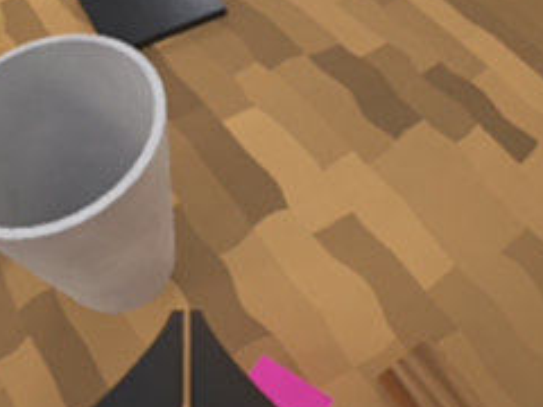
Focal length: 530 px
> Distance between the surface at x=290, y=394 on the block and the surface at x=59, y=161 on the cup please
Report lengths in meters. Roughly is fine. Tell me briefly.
Estimated: 0.14m.
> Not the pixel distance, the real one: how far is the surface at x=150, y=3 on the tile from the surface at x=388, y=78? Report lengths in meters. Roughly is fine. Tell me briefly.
Around 0.16m.
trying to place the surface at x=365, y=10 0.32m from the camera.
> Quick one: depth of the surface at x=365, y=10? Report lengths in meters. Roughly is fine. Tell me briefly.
Estimated at 0.33m.
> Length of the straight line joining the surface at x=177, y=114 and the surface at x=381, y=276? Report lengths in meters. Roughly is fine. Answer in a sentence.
It's about 0.14m.
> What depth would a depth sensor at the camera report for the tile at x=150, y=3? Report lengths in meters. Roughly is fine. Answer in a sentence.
The camera is 0.32m from the tile at x=150, y=3.
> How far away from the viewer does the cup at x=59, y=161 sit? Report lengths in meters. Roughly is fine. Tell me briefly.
Estimated at 0.21m.
